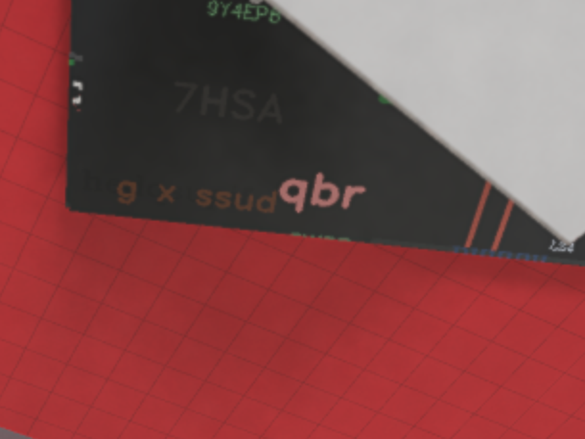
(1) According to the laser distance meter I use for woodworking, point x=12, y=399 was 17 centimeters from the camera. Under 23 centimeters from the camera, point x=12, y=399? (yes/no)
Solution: yes
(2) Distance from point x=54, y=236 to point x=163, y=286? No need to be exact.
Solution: Straight line: 2 centimeters.
